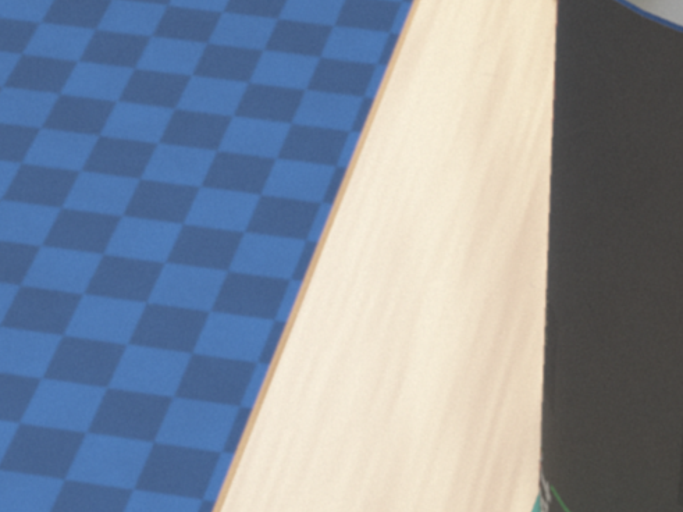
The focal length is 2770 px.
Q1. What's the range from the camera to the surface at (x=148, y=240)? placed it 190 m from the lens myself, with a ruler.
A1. About 188 cm, going by the photo. Is 190 m a typo?

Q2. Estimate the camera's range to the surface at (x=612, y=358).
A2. 42 cm

